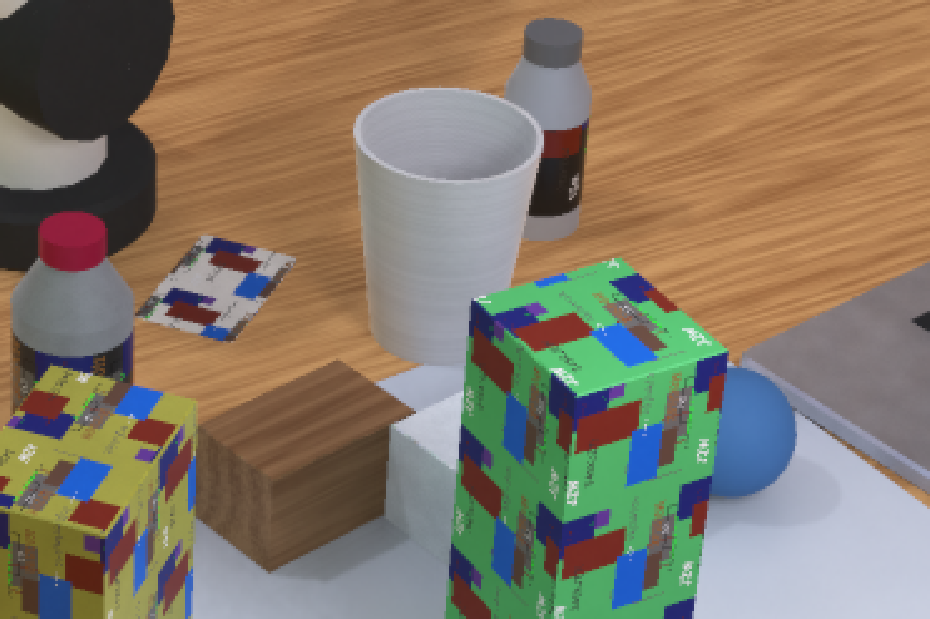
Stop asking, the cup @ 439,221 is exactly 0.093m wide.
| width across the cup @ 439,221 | 0.093m. |
